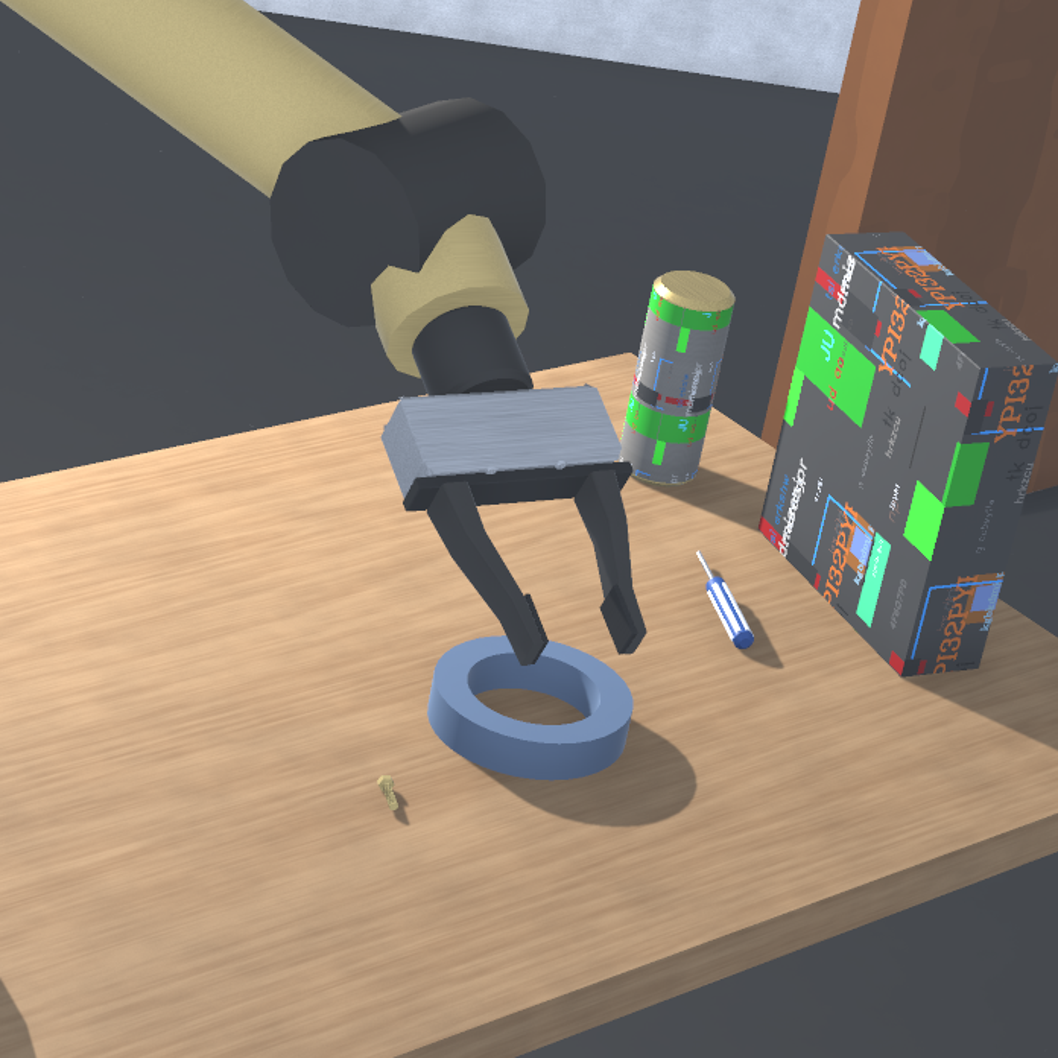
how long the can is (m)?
0.14
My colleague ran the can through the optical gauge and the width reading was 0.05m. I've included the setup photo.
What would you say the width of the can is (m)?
0.05
